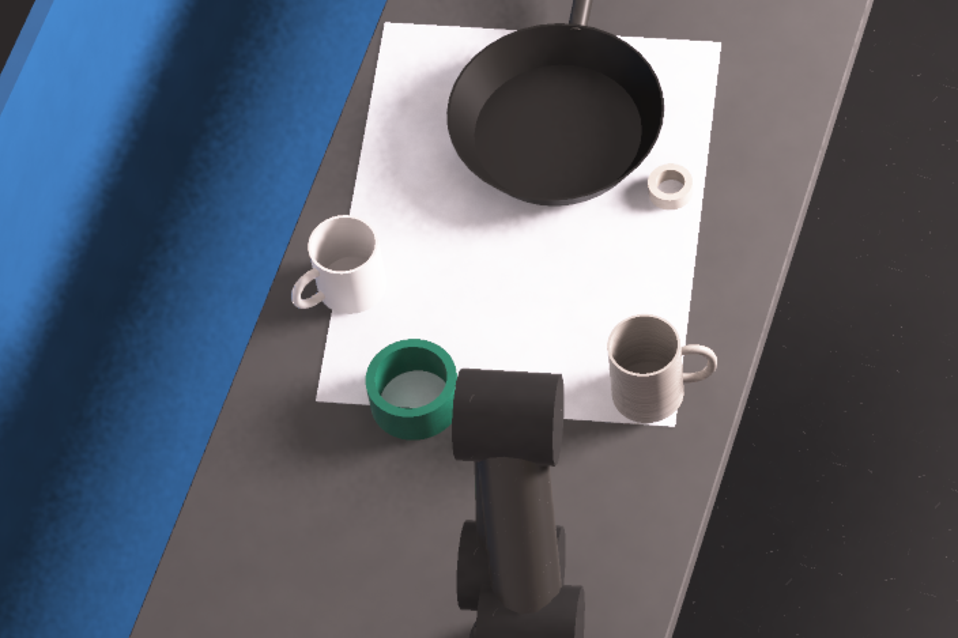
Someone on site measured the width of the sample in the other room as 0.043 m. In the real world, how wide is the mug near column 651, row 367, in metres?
0.1
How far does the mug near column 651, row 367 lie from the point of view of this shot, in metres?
3.53
